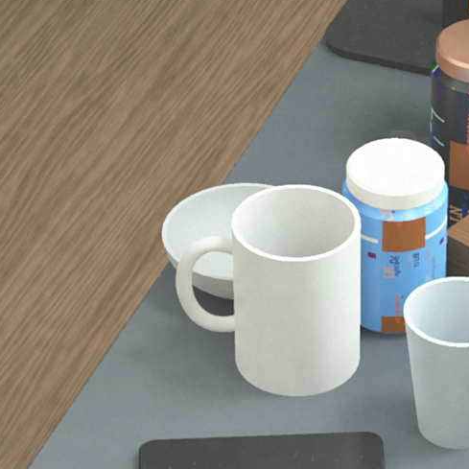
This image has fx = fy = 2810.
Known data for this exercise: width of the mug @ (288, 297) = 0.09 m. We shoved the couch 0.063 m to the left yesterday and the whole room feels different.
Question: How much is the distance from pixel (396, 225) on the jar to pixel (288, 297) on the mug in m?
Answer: 0.07 m

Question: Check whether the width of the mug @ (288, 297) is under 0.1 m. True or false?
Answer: True

